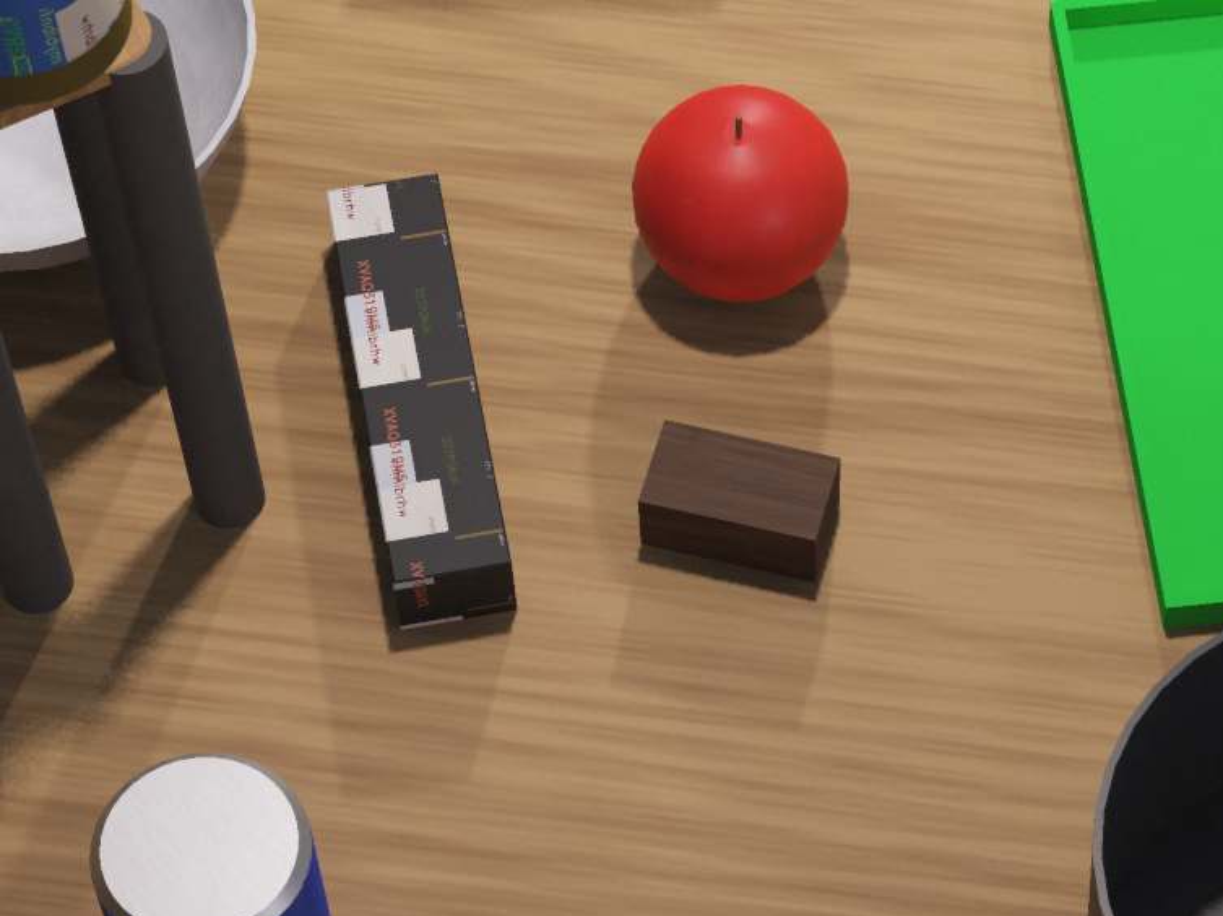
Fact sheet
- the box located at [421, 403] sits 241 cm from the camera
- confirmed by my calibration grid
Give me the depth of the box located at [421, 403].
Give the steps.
Distance = 241.0 cm (your figure)
So the depth is 241.0 cm.
